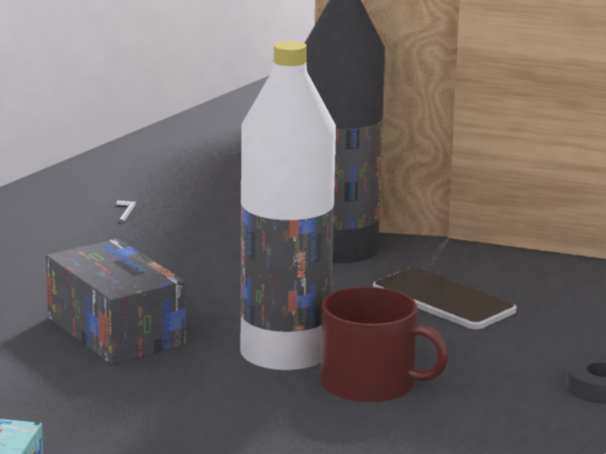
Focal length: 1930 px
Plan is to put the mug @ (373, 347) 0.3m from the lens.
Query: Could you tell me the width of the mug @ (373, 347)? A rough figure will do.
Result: The width of the mug @ (373, 347) is 0.1m.
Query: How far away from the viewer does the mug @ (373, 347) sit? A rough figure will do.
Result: The z-distance from the camera to the mug @ (373, 347) is 1.8m.
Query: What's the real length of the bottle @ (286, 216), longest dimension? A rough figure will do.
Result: The longest visible dimension of the bottle @ (286, 216) is 0.3m.
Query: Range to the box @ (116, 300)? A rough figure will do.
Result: The distance between the lens and the box @ (116, 300) is 1.8m.
